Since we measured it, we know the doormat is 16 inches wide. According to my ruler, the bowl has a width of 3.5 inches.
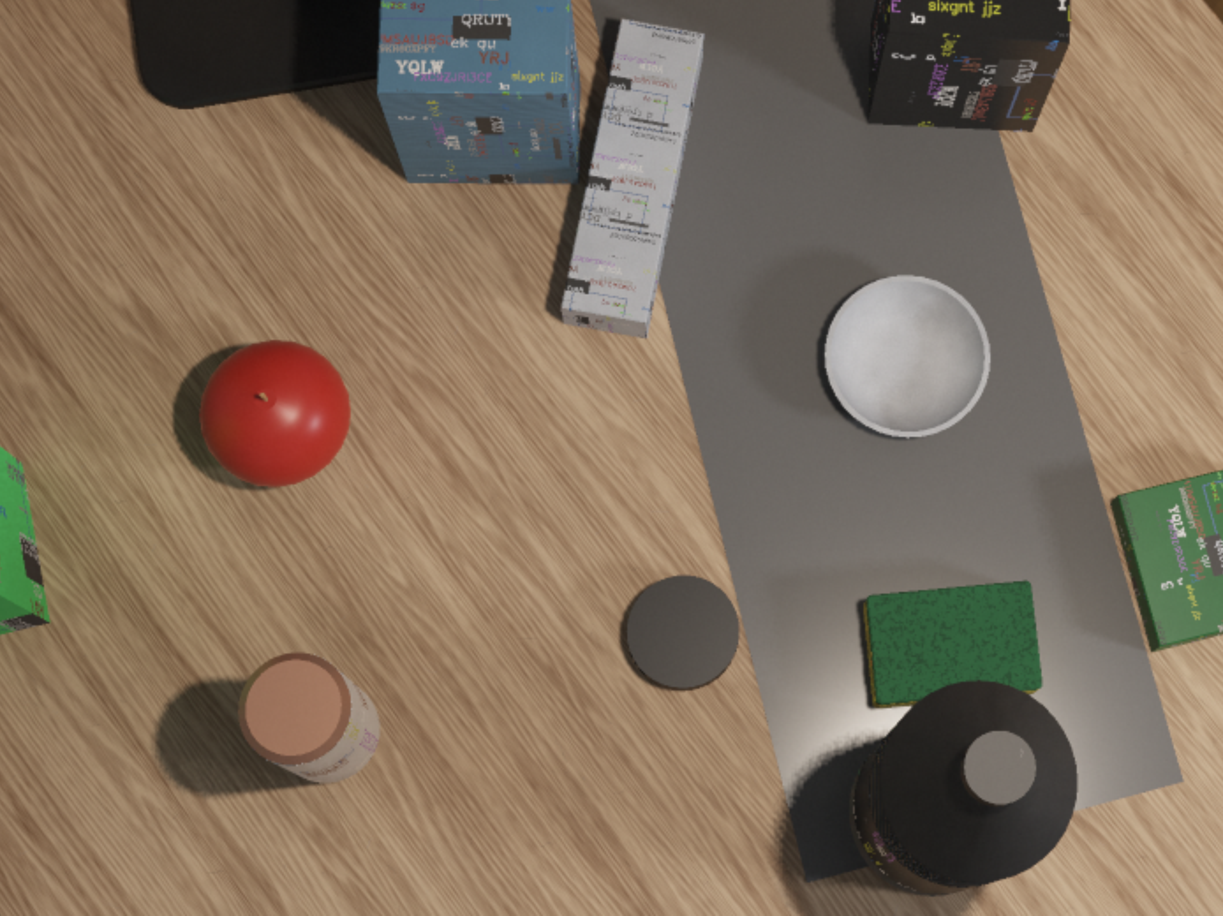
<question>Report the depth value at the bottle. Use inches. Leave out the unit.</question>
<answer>43.7</answer>
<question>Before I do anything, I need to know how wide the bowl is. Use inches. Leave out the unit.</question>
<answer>3.5</answer>
